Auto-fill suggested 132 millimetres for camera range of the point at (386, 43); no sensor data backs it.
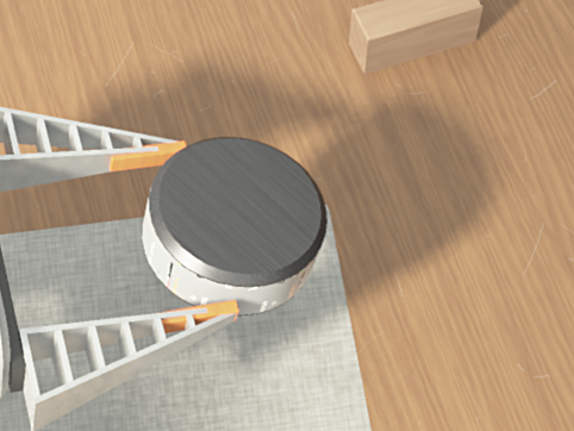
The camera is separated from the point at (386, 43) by 759 millimetres.
